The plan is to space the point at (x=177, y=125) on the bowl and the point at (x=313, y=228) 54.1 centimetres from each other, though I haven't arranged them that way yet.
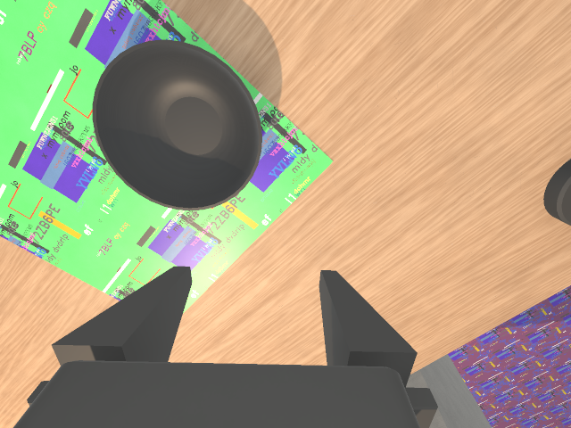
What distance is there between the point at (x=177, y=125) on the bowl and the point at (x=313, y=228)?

19.2 centimetres

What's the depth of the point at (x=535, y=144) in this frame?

31.1 centimetres

